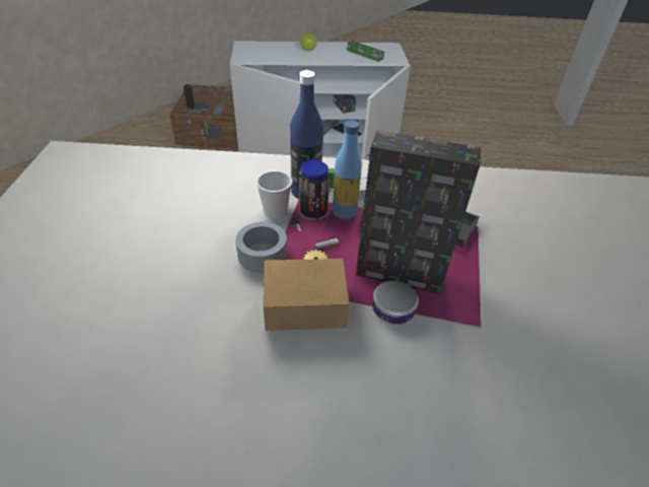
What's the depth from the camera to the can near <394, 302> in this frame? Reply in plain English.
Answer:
About 884 millimeters from the camera.
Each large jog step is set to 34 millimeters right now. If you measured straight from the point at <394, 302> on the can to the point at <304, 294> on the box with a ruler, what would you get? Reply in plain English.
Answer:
They're about 172 millimeters apart.
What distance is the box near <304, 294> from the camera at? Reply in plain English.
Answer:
846 millimeters or so.
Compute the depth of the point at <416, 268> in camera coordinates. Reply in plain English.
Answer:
Roughly 920 millimeters.
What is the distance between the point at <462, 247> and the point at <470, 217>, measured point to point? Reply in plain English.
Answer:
Just about 96 millimeters.
